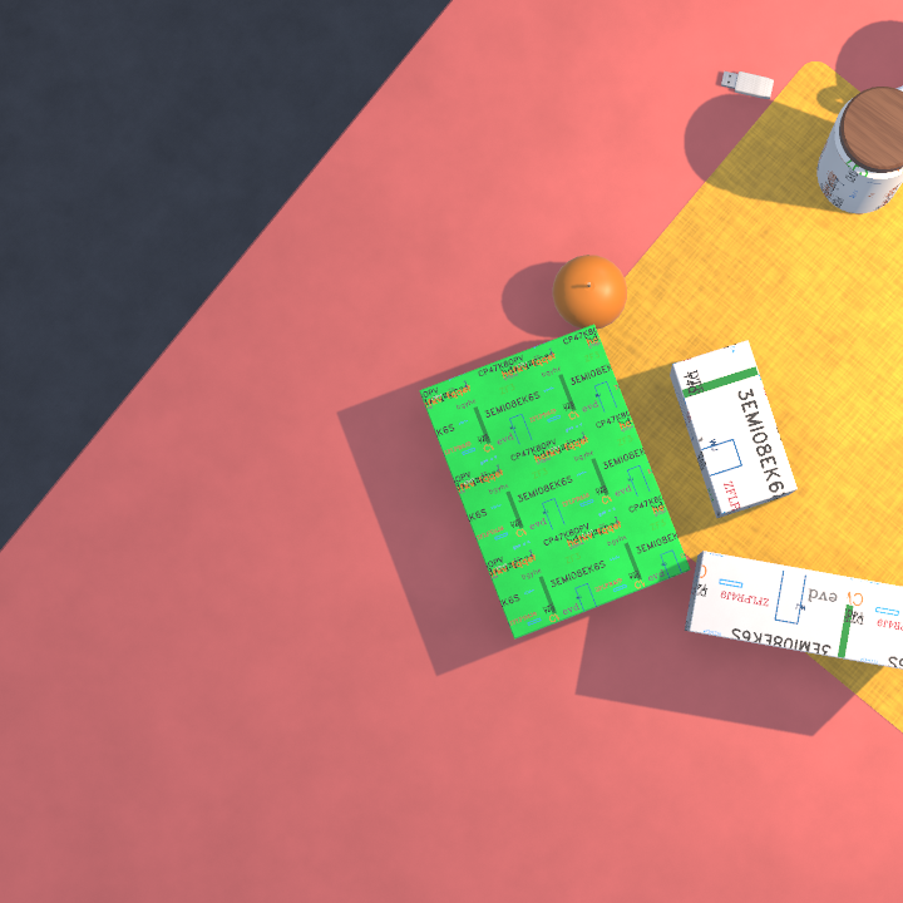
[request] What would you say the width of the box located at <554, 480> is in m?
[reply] 0.15 meters
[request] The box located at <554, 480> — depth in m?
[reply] 1.37 meters
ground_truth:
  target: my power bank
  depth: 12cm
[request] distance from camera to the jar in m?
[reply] 1.32 meters
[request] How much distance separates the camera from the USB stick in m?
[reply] 1.46 meters
